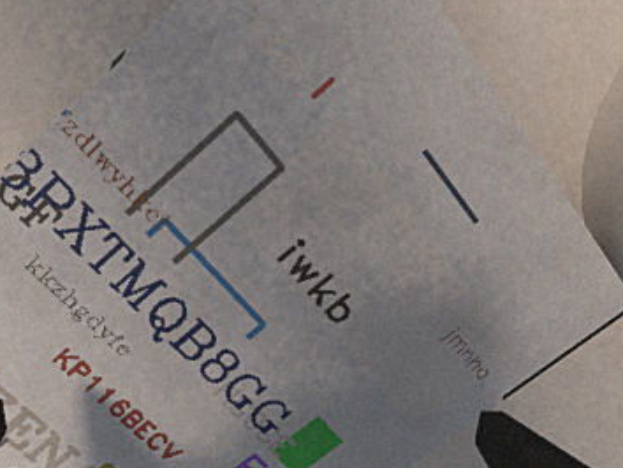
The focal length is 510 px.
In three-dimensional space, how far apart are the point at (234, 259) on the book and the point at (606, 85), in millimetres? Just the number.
98
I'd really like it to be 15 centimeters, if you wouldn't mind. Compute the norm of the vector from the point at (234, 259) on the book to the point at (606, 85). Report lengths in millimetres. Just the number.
98
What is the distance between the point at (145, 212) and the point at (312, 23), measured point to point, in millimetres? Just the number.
53
